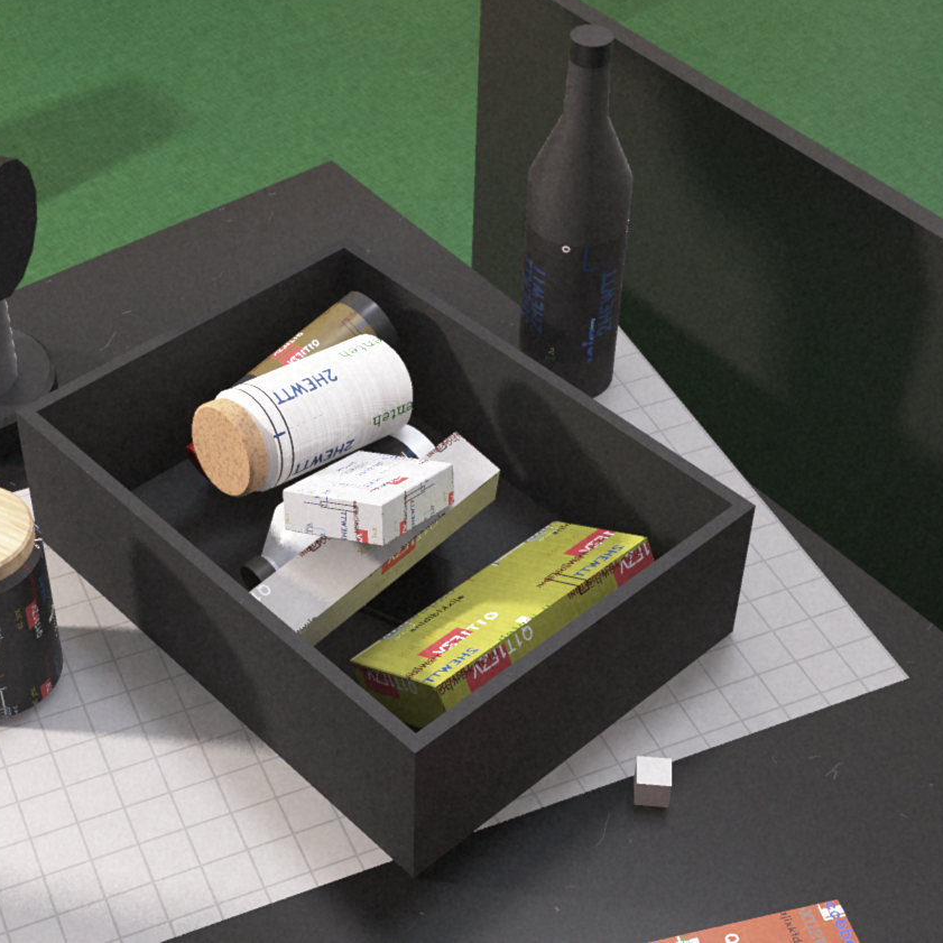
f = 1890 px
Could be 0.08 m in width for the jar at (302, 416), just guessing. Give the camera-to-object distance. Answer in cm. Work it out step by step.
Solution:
Physical size ≈ 6.9 cm
Opposite edges: (283, 366), (322, 463)
Apparent size = sqrt((322 - 283)^2 + (463 - 366)^2) = 105 px
Distance = focal length * physical size / apparent size = 1890 * 6.9 / 105 = 124.2 cm
